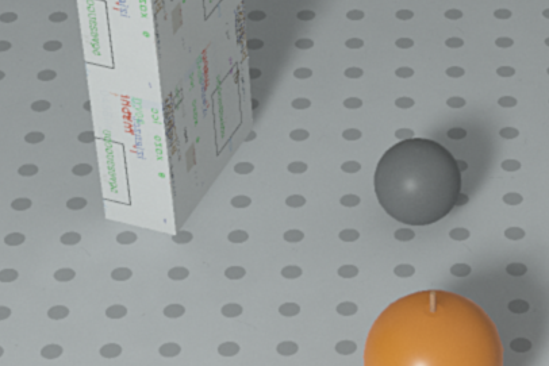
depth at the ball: 111.6 cm
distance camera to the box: 106.6 cm
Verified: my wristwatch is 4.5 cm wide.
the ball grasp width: 4.1 cm
